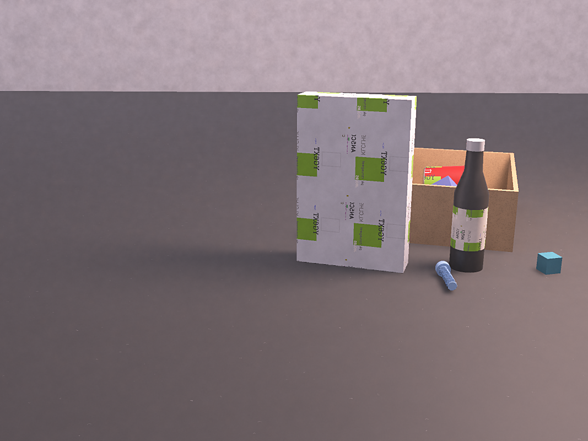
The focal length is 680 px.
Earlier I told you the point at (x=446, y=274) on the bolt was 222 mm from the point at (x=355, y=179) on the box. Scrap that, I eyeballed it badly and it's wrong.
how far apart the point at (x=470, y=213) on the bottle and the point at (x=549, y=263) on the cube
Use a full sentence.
A string stretched from the point at (x=470, y=213) on the bottle to the point at (x=549, y=263) on the cube would measure 168 mm.
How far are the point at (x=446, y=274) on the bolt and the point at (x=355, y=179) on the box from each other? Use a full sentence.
The straight-line distance between the point at (x=446, y=274) on the bolt and the point at (x=355, y=179) on the box is 223 mm.
